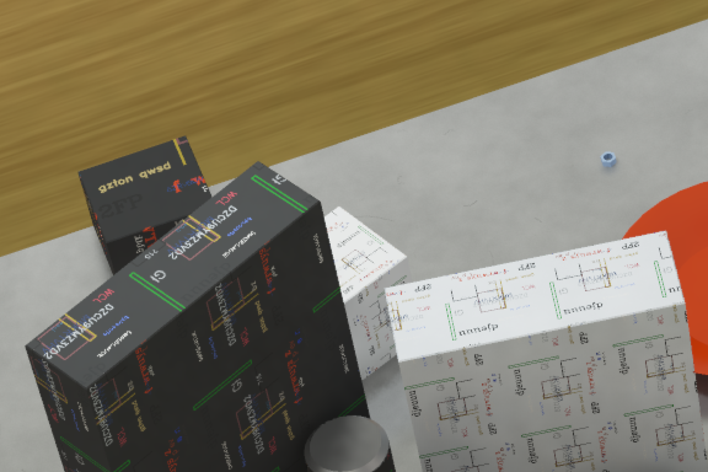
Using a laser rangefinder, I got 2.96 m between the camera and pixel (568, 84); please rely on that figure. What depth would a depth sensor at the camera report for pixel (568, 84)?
2.96 m
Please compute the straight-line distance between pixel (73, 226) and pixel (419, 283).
~0.85 m
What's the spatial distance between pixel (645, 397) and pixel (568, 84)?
~0.44 m
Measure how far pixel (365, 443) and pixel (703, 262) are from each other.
~0.35 m
